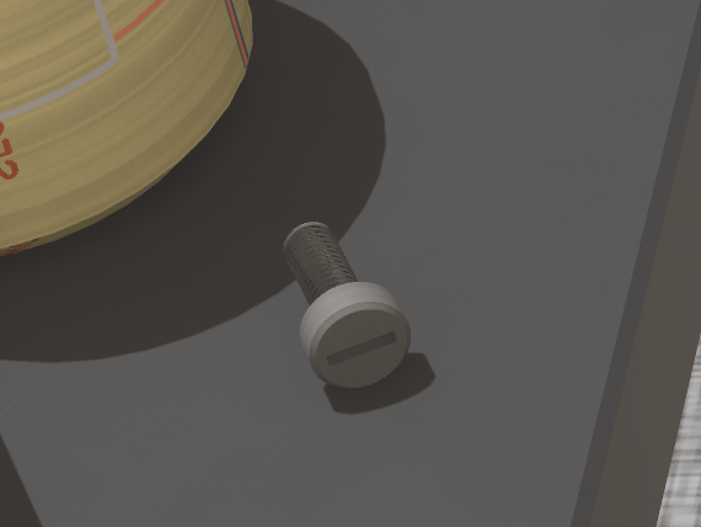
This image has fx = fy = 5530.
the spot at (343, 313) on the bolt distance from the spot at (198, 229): 5 cm.
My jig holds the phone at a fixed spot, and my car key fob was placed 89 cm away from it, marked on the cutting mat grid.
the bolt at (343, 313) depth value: 78 cm.
